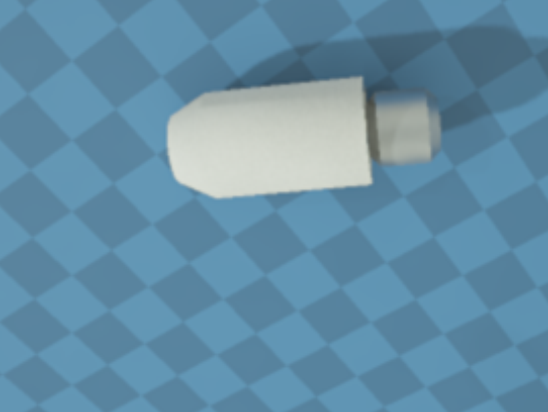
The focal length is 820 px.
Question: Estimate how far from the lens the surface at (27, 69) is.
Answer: Maybe 6.9 in.

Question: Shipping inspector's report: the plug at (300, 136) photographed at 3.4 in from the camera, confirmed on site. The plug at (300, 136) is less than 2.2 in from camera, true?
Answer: no

